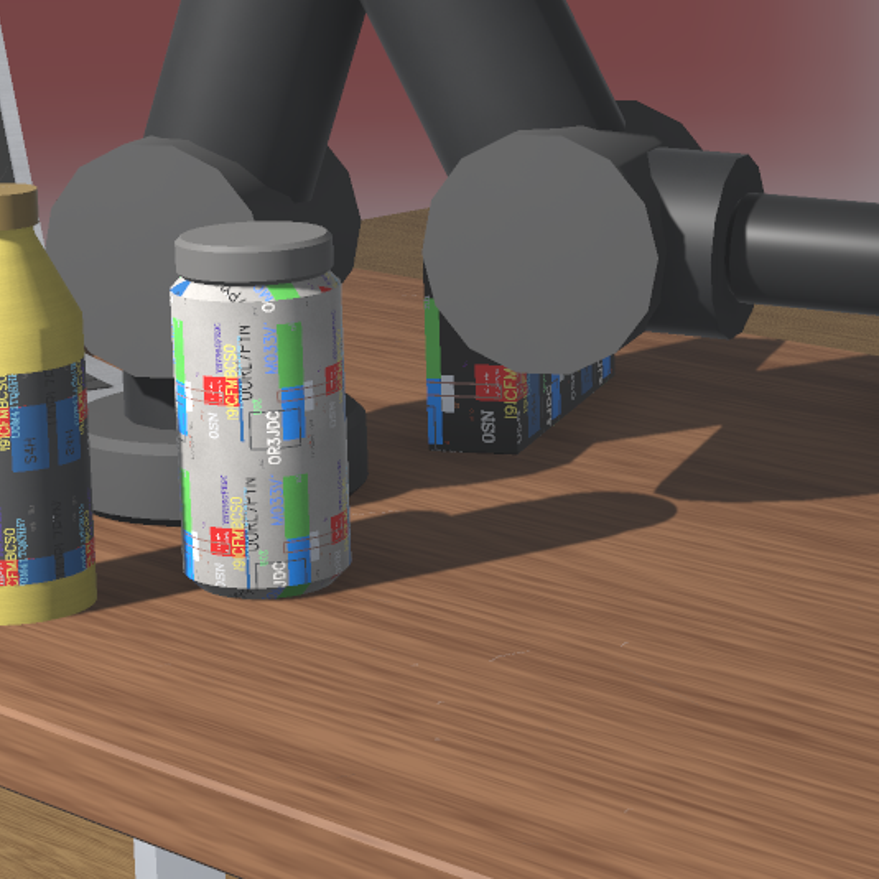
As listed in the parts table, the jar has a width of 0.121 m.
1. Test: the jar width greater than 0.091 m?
yes
